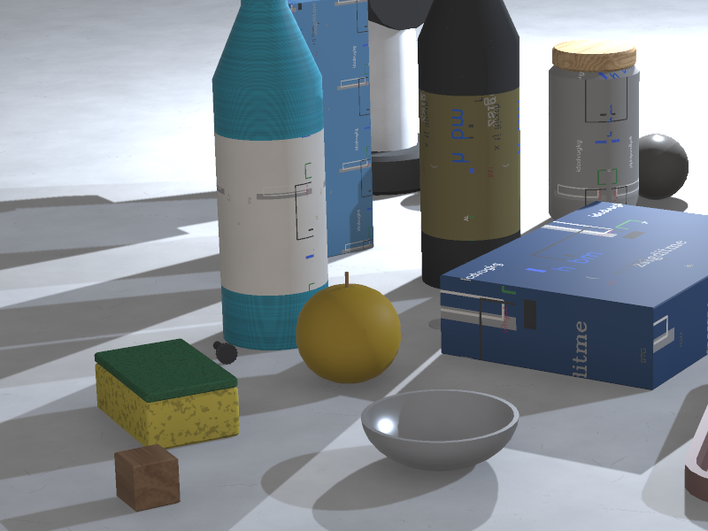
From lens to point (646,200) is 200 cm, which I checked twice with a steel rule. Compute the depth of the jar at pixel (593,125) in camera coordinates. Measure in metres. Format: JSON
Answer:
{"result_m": 1.88}
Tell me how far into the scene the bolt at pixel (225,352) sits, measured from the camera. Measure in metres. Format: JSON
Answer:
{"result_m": 1.59}
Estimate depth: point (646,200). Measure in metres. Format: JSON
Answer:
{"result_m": 2}
